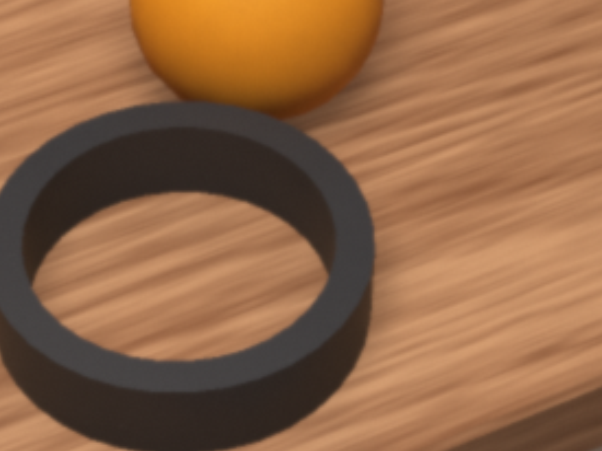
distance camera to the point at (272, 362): 0.531 meters
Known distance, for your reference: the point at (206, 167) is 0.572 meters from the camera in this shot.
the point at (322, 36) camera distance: 0.56 meters
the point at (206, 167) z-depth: 0.572 meters
